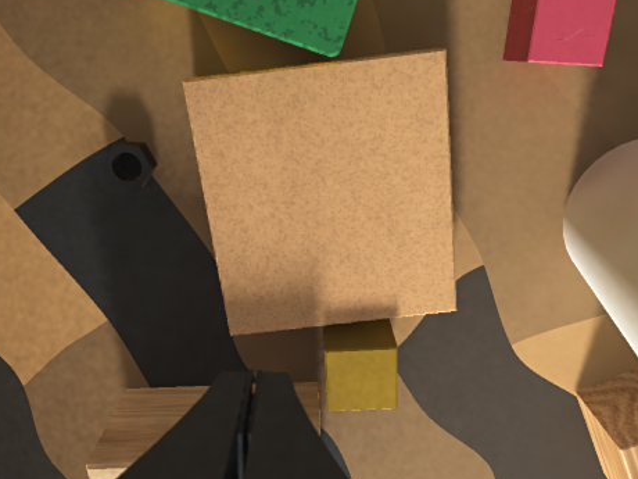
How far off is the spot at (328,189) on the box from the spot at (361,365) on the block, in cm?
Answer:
The distance from the spot at (361,365) on the block to the spot at (328,189) on the box is 6.9cm.
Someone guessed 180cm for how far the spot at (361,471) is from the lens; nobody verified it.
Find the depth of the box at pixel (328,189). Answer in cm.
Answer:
Along the camera's viewing axis, the box at pixel (328,189) is 19.3cm out.
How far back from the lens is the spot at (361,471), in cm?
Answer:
The range from the camera to the spot at (361,471) is 26cm.
